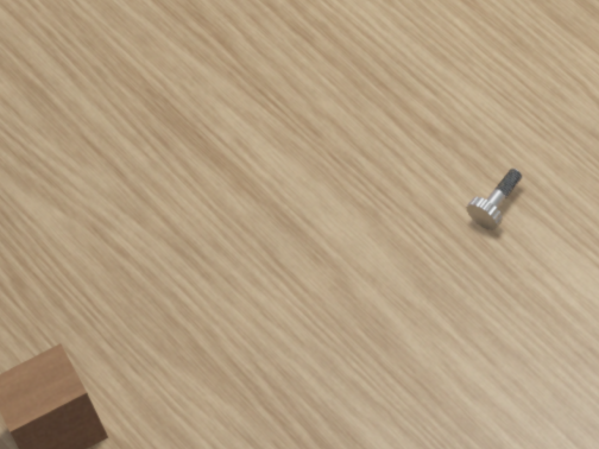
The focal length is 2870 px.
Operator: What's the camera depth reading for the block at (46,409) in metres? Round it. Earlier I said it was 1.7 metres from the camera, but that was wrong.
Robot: 1.4
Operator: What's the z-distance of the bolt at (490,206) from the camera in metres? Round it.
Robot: 1.4
